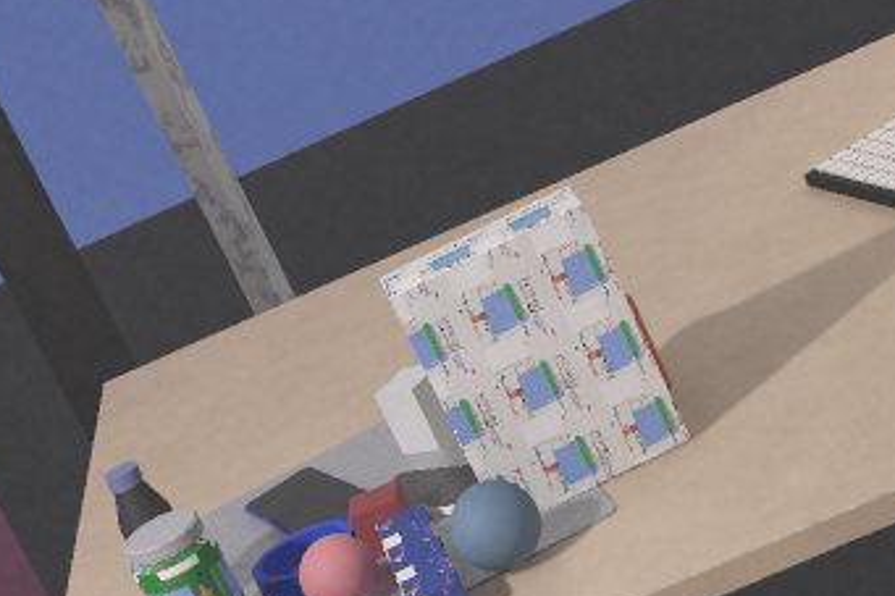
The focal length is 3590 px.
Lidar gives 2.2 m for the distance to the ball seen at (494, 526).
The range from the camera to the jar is 2.27 m.
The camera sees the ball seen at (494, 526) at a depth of 2.2 m.
